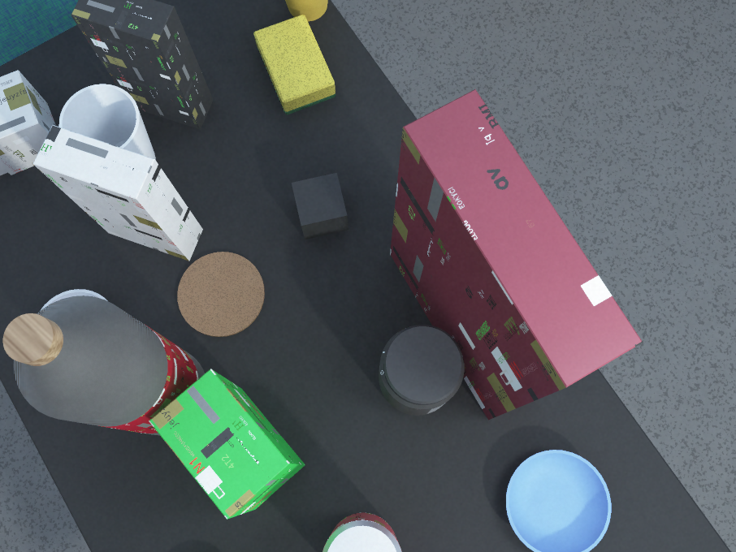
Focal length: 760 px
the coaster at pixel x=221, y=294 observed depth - 0.778 meters.
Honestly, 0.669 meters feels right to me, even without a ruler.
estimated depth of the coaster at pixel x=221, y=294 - 0.778 meters.
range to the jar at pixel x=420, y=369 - 0.658 meters.
